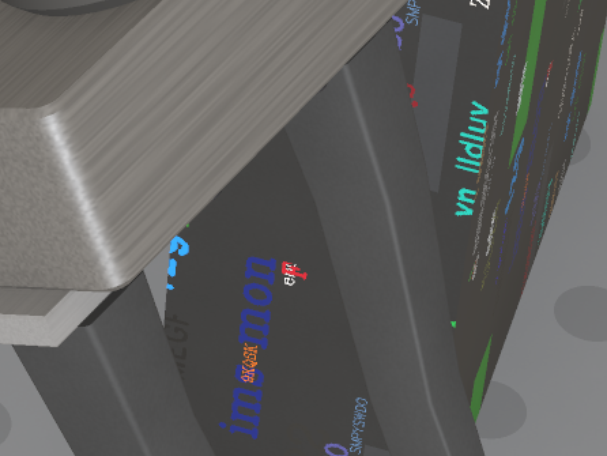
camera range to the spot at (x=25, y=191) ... 630 mm
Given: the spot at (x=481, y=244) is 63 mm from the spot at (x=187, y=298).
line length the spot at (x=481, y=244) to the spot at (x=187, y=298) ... 63 mm
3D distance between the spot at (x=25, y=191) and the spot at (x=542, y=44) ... 230 mm
